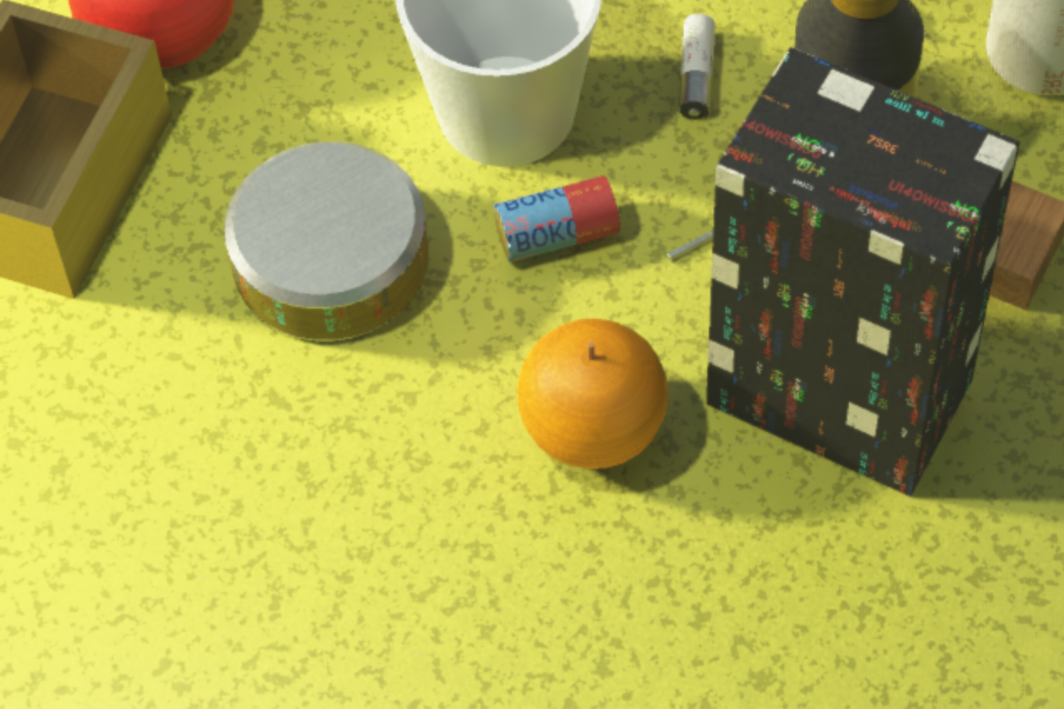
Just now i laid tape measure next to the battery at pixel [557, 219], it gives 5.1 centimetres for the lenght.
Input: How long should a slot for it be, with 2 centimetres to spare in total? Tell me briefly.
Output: That comes to 7.1 centimetres.
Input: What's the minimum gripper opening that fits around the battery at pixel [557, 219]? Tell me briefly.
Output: The true width of the battery at pixel [557, 219] is 2.4 centimetres.
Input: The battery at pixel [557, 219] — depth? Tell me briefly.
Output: The battery at pixel [557, 219] is at a depth of 118.3 centimetres.
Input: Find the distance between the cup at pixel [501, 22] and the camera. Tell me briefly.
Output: The camera sees the cup at pixel [501, 22] at a depth of 124 centimetres.
